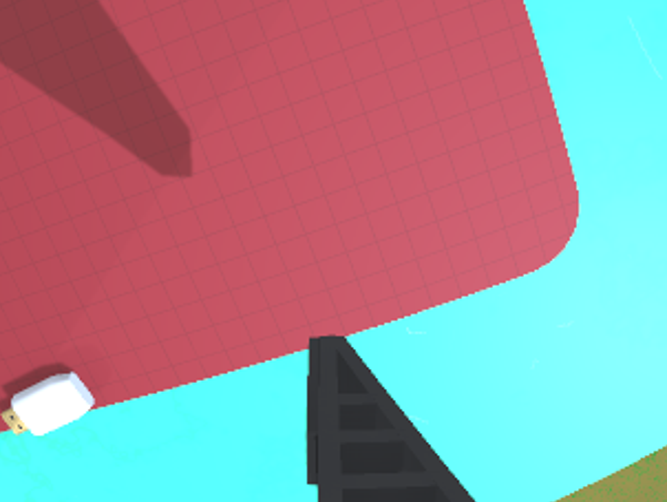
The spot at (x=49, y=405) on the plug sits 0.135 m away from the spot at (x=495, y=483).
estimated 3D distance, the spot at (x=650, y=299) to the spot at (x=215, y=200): 0.124 m
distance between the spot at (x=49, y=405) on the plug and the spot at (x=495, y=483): 0.135 m
